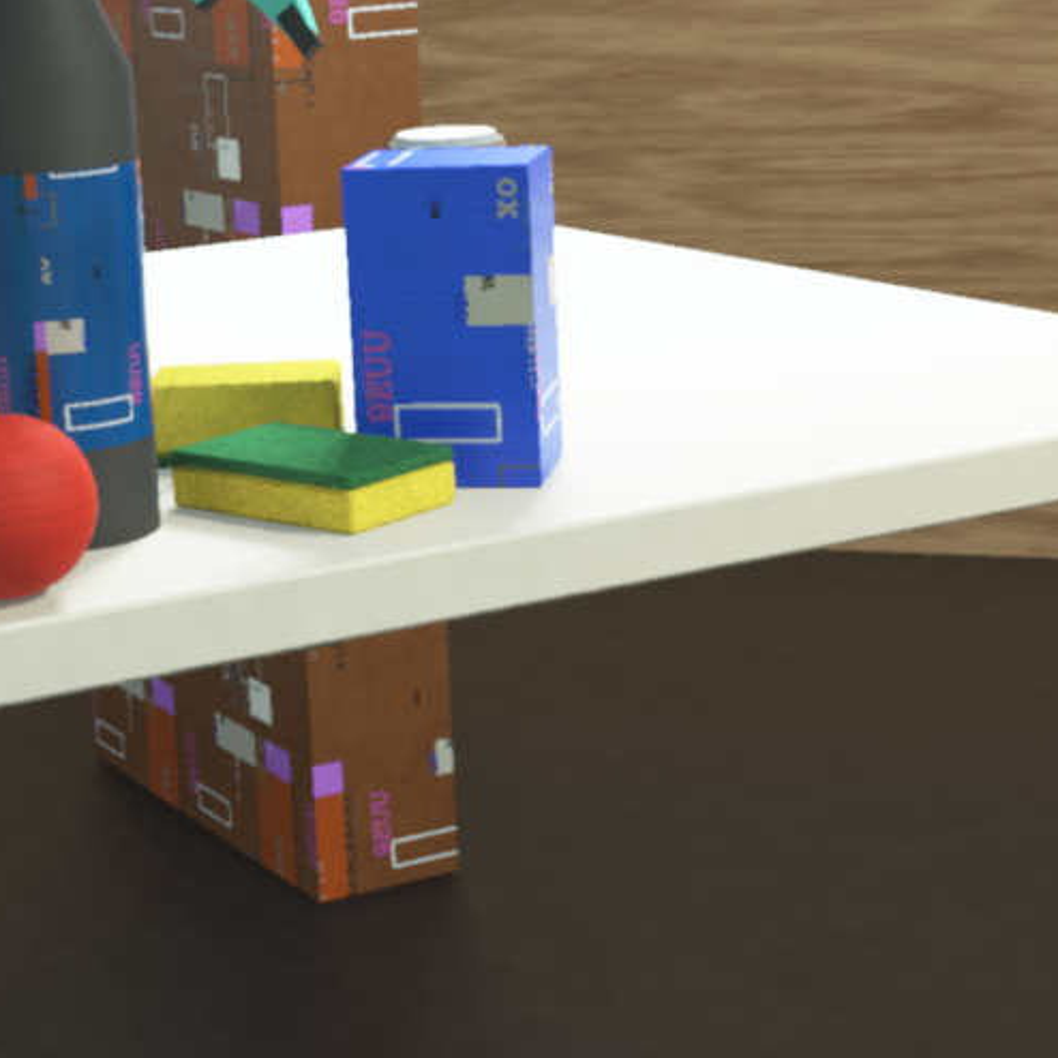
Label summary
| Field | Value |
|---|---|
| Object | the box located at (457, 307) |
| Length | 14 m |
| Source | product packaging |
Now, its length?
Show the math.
14 m can't be right, so I'll go by the picture.
Distance ≈ 118.4 cm
Edge pixels: (445, 150), (459, 486)
Apparent size = sqrt((459 - 445)^2 + (486 - 150)^2) = 336 px
Focal length ≈ 2850 px
Real size = distance * apparent size / focal length = 118.4 * 336 / 2850 = 14.0 cm
